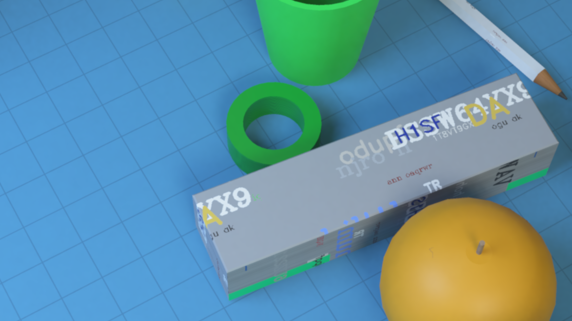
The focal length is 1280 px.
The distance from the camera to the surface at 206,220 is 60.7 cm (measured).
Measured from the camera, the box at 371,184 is 61.7 cm away.
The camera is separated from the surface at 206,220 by 60.7 cm.
